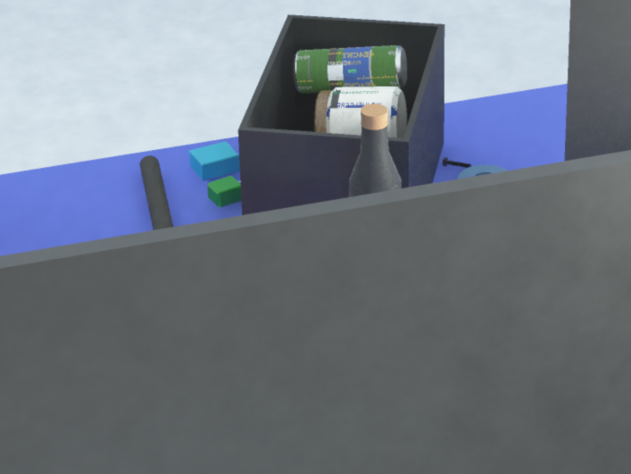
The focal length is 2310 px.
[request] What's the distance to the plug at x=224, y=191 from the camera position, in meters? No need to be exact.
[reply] About 2.9 m
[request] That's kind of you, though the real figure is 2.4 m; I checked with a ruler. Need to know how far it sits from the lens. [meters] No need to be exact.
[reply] 2.4 m
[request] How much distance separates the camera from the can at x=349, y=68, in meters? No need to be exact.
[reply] About 2.4 m
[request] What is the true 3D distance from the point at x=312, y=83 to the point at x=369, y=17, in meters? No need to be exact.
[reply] About 1.8 m
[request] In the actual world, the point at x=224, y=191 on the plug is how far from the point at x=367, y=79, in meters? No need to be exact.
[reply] About 0.2 m
